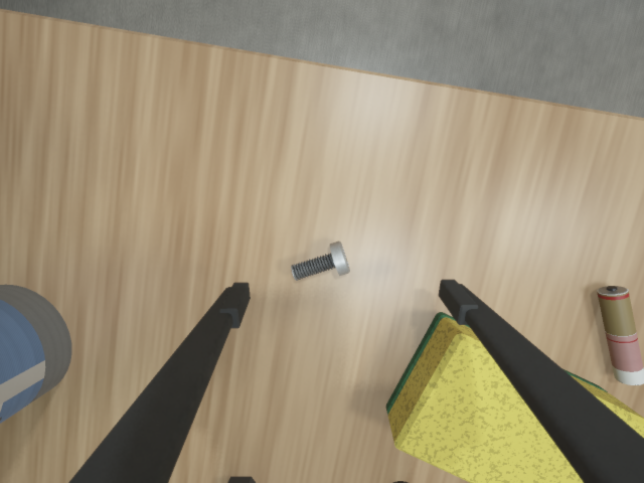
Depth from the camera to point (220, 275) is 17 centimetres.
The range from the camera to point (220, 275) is 17 centimetres.
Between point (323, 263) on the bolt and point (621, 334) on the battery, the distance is 15 centimetres.
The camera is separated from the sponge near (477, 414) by 14 centimetres.
